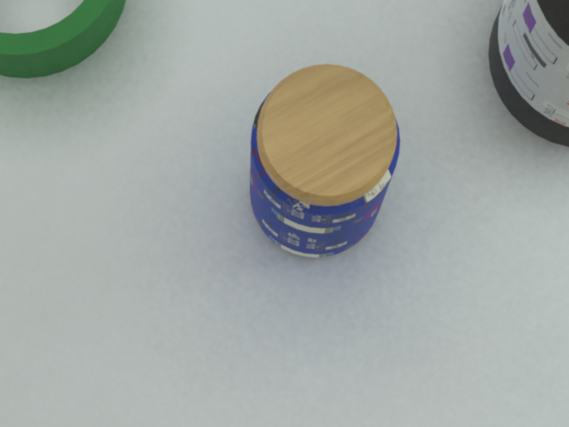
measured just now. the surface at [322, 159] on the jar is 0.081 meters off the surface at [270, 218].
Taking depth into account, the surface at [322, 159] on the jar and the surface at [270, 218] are 0.081 meters apart.
